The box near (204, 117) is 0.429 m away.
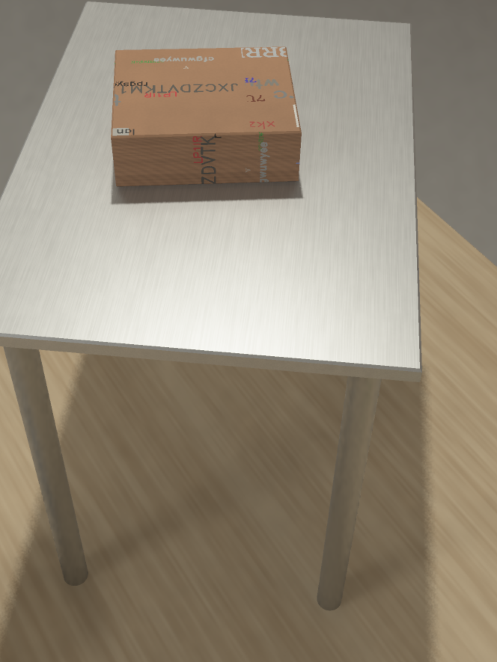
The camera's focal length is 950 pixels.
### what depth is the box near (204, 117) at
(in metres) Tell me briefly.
Based on your figure, 0.429 m.

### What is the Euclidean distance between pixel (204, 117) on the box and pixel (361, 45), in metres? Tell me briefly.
Straight line: 0.142 m.

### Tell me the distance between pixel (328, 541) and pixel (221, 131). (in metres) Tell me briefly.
I get 0.225 m.

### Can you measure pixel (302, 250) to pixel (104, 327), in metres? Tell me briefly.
I get 0.093 m.

